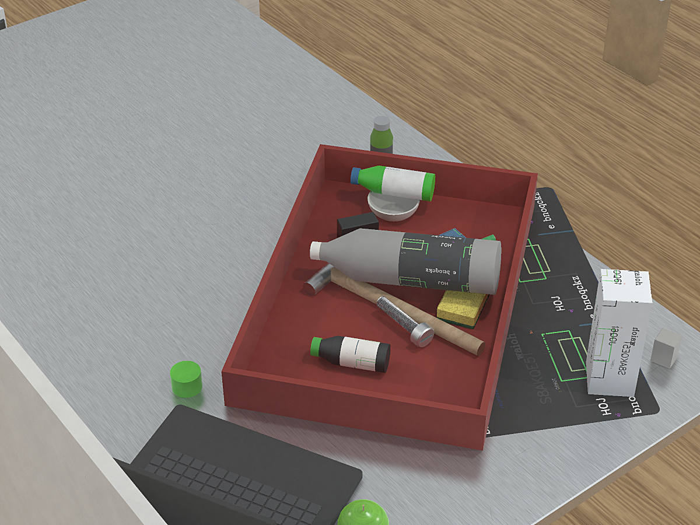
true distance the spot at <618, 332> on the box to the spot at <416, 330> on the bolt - 0.3m
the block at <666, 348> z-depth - 2.1m
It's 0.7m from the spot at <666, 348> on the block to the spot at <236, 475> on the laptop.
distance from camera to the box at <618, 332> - 2m
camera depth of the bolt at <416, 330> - 2.1m
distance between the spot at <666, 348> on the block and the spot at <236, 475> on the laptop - 0.7m
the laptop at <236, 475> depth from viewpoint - 1.9m
